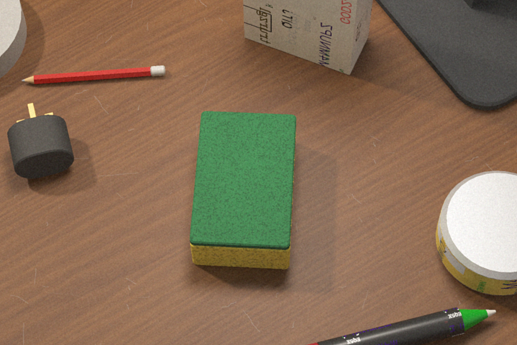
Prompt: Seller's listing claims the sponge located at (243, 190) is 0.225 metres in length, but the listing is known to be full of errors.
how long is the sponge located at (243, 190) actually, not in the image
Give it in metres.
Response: 0.113 metres.

